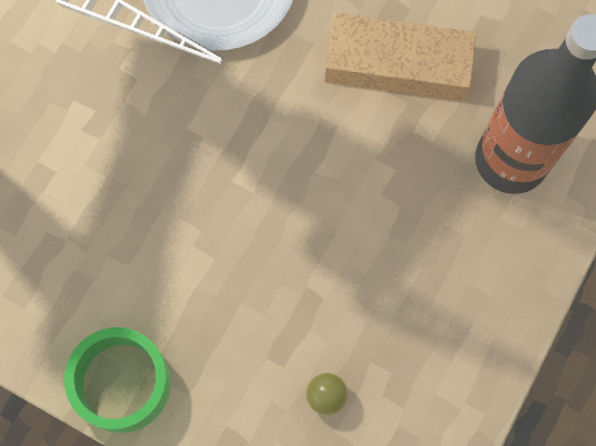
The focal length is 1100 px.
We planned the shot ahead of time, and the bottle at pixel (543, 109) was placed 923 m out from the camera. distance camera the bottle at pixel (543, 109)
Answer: About 923 millimeters, going by the photo. Is 923 m a typo?
